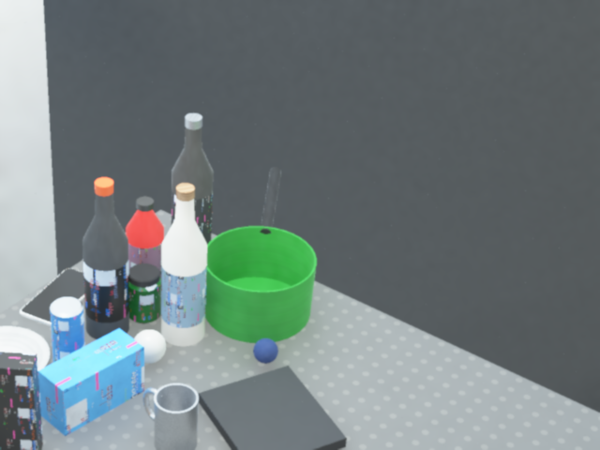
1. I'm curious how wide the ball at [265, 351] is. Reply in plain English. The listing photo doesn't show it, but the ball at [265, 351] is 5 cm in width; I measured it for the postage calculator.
5 cm, as you mentioned.
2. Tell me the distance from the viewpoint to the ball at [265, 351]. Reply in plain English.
261 cm.
